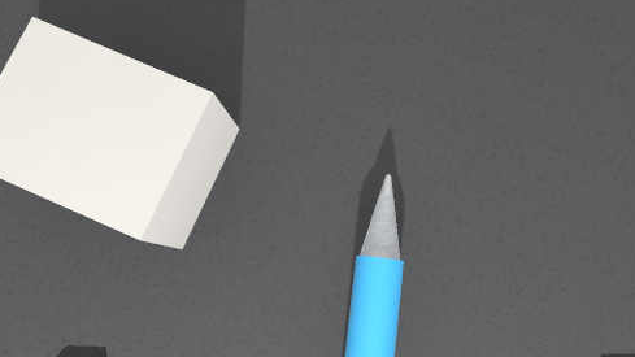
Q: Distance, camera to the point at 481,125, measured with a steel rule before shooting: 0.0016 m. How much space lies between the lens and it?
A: That 0.0016 m doesn't fit this picture. I'd estimate 0.224 m.
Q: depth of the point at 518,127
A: 0.223 m
